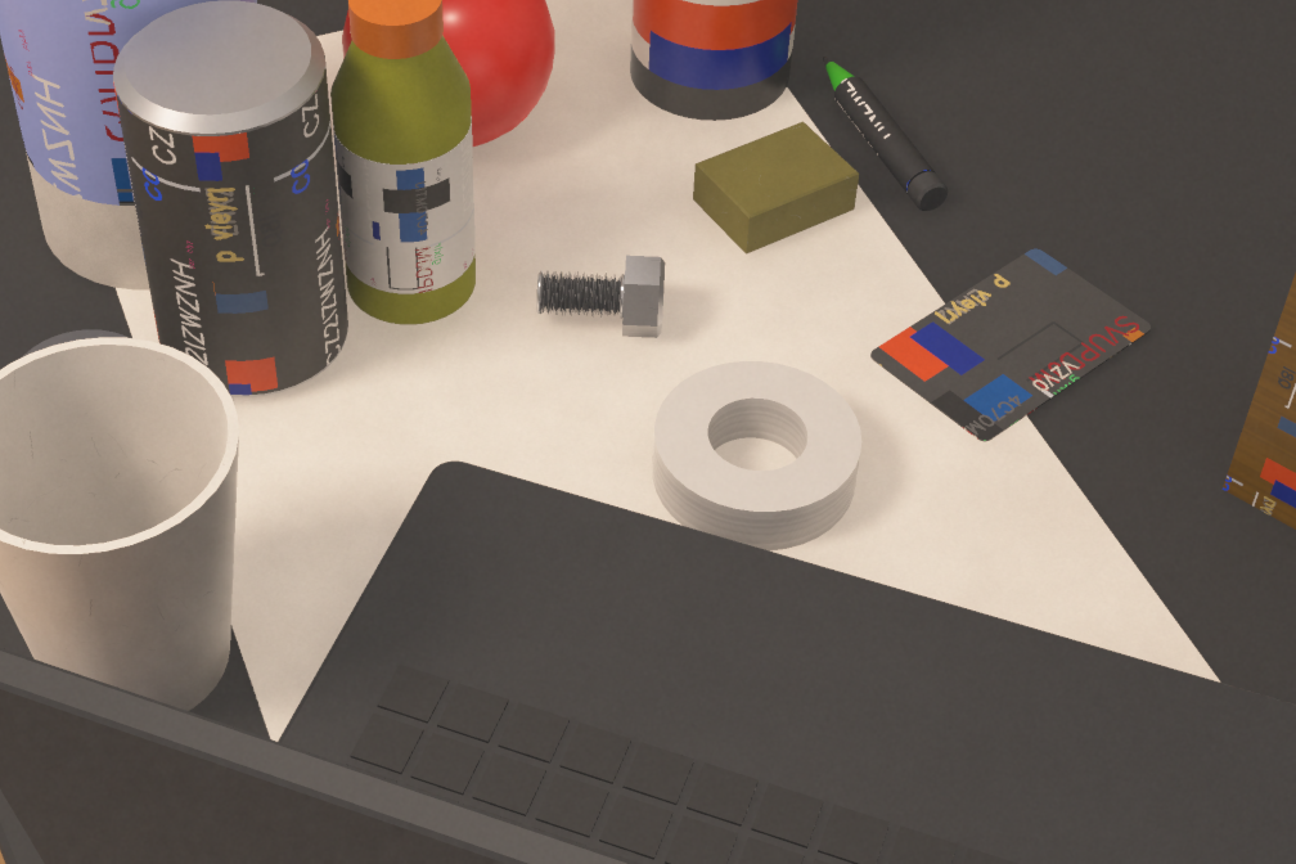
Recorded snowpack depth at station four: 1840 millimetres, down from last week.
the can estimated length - 133 millimetres
